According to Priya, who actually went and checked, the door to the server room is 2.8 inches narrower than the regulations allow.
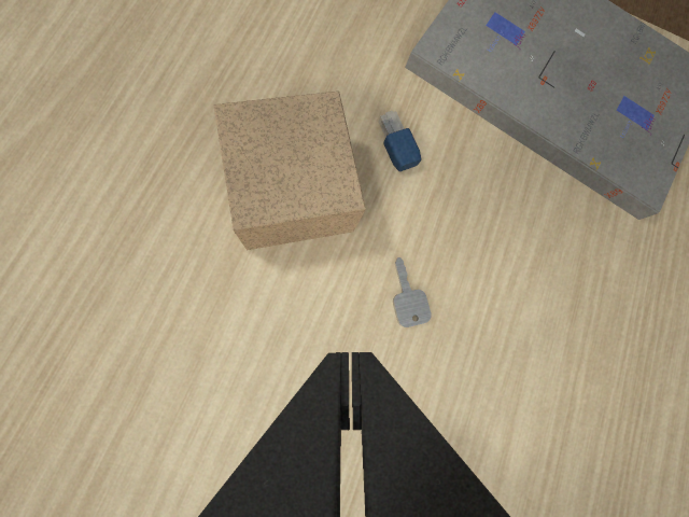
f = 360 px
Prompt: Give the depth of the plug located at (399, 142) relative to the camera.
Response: 9 inches

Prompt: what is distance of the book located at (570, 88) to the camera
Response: 9.9 inches

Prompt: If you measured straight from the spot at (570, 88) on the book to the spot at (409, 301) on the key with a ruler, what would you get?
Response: 7.5 inches

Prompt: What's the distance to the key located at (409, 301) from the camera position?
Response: 8.6 inches

